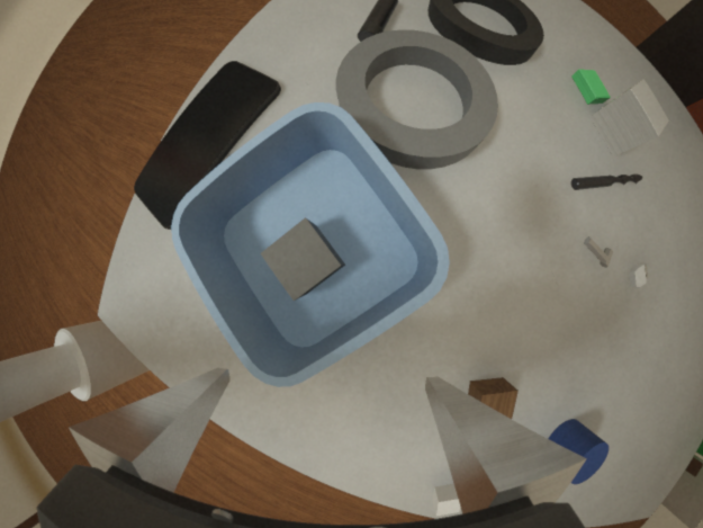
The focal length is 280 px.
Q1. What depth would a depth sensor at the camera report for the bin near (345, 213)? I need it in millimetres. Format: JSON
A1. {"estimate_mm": 181}

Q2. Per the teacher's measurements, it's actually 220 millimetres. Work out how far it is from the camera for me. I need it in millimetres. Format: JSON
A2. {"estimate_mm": 220}

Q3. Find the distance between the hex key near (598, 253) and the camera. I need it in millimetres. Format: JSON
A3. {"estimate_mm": 199}

